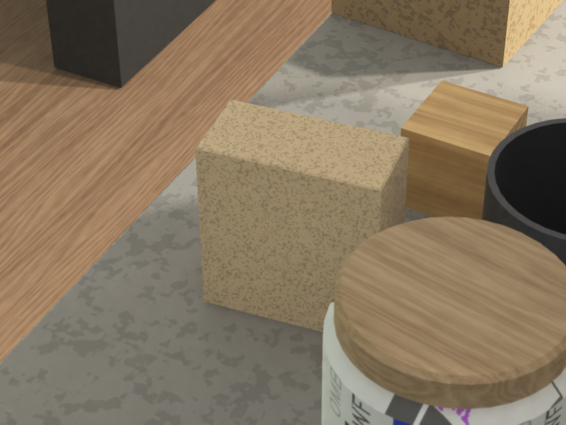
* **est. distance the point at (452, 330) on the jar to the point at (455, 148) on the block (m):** 0.209
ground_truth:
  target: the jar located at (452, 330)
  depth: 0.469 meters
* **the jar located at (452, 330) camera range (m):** 0.469
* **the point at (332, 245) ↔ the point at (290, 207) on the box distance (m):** 0.024
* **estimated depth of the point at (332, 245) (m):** 0.601
